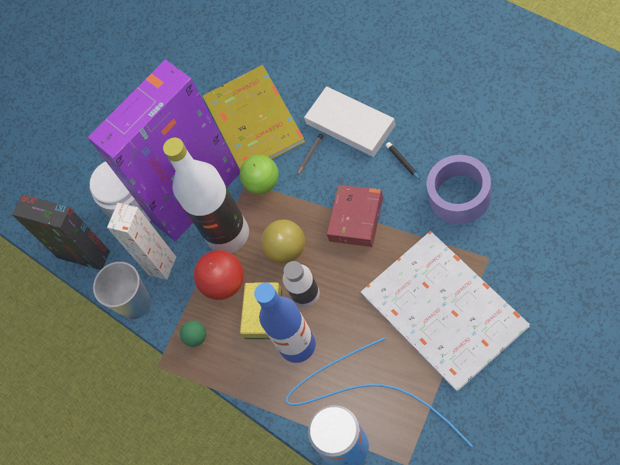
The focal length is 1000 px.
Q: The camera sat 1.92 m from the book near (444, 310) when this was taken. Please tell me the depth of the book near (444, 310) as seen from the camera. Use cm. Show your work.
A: Depth ≈ 192.0 cm (your figure)
Answer: 192.0 cm
